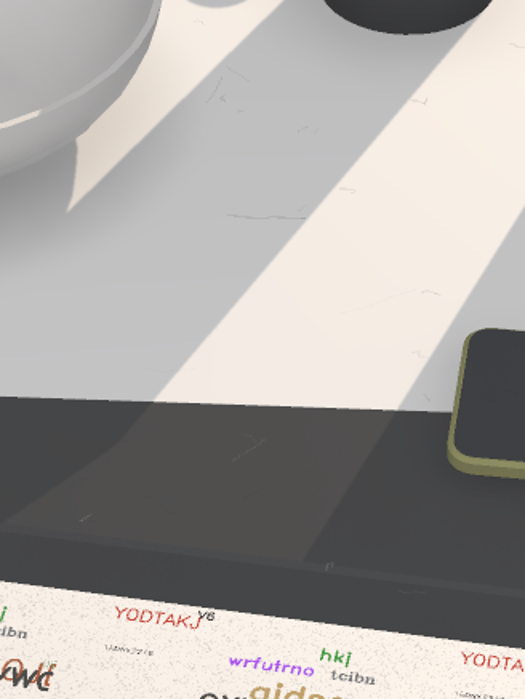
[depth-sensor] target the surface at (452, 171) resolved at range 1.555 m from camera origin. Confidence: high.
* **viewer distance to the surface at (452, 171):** 1.555 m
